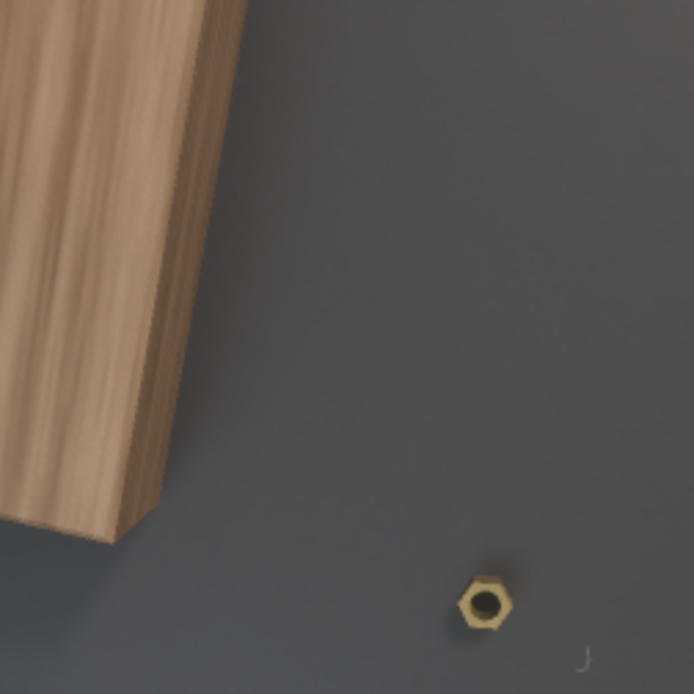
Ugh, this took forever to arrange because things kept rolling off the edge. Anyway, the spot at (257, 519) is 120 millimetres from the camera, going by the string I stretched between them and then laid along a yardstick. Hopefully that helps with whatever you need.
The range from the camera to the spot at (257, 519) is 120 millimetres.
